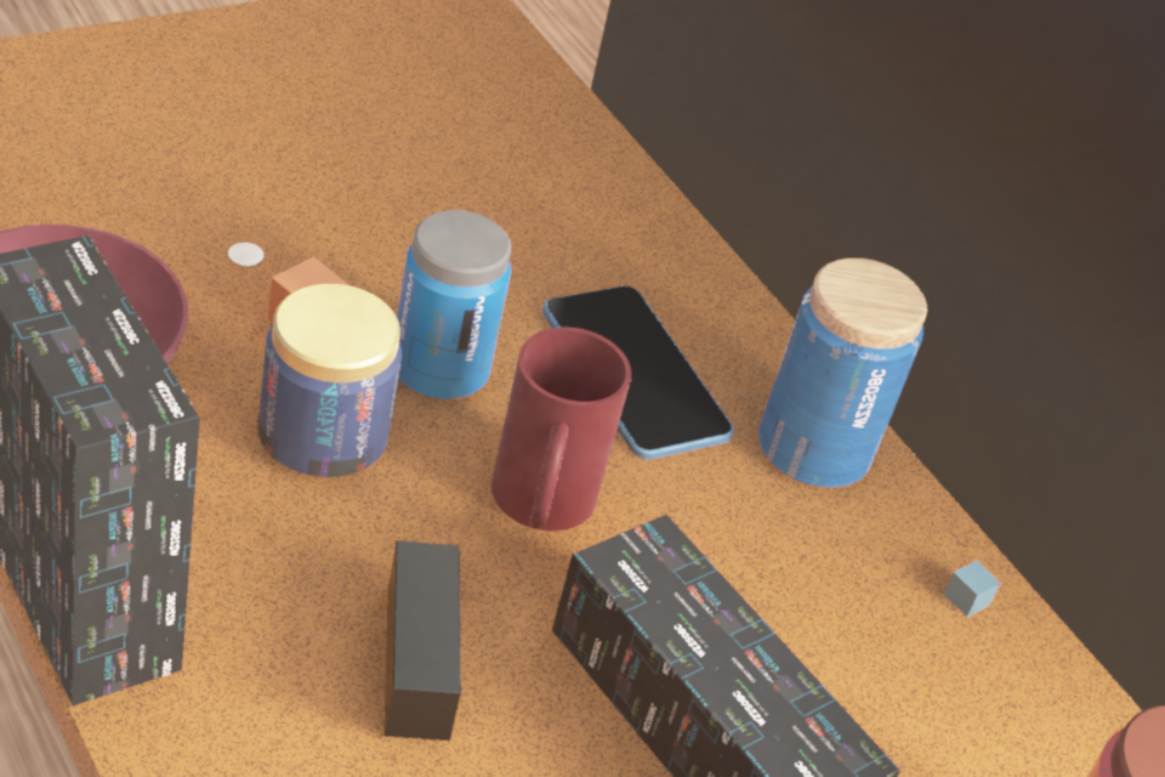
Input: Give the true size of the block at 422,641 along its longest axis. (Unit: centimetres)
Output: 11.3 centimetres
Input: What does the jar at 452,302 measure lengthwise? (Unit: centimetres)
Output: 12.2 centimetres
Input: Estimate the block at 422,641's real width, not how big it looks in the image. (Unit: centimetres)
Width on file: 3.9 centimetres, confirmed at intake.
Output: 3.9 centimetres
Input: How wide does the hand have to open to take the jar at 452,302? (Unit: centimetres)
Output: 6.4 centimetres
